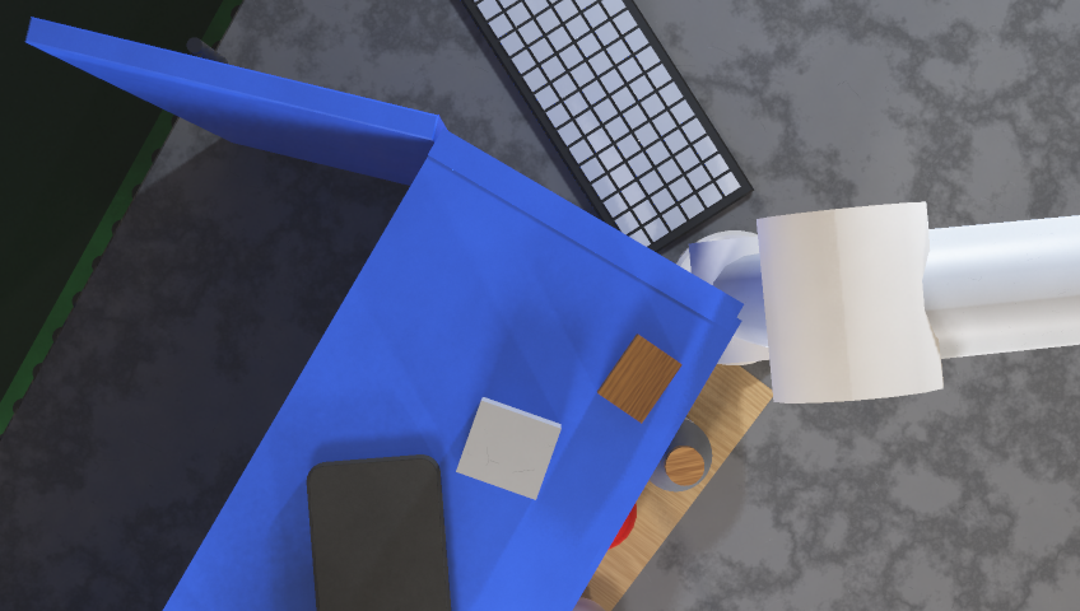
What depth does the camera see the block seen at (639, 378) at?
938 millimetres.
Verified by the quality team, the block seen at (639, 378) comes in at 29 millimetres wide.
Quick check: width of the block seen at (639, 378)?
29 millimetres.
